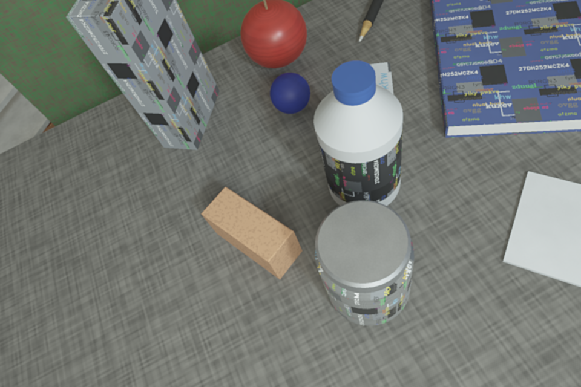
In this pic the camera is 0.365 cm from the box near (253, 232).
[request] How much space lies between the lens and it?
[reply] About 0.365 m, going by the photo. Is 0.365 cm a typo?
